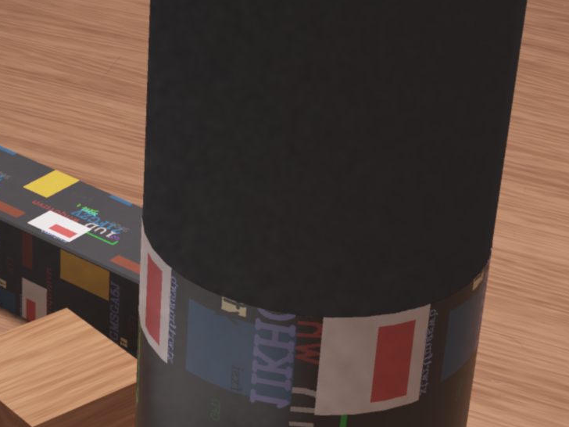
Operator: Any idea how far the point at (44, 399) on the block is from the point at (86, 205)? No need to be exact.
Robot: Approximately 11cm.
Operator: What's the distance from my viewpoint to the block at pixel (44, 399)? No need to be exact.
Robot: Approximately 60cm.
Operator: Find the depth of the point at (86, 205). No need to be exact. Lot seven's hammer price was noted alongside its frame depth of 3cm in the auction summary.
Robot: Approximately 69cm.
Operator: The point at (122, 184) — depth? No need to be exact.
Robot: Approximately 79cm.
